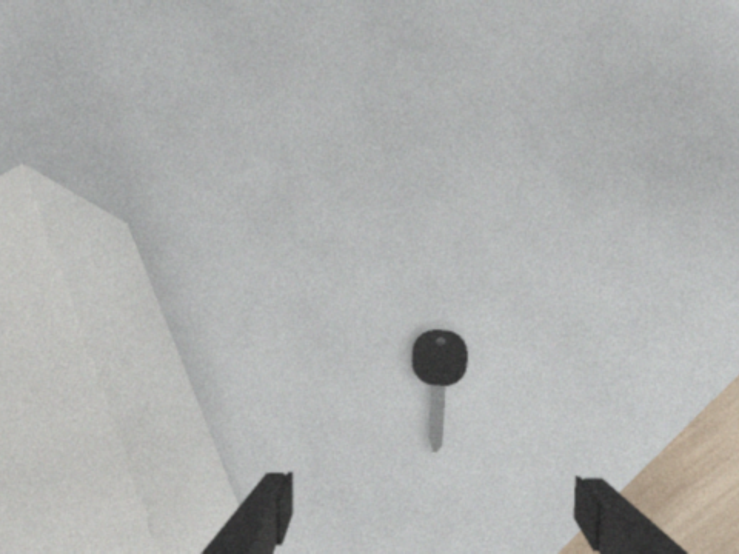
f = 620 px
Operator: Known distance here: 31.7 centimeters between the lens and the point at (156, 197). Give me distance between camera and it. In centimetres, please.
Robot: 31.7
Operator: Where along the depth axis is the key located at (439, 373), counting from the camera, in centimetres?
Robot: 27.4
